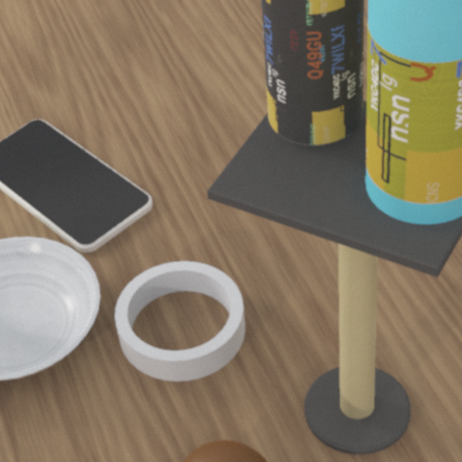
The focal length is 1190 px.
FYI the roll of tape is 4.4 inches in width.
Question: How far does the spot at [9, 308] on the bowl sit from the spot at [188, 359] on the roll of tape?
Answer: ~7.6 inches

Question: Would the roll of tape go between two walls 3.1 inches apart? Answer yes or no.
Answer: no

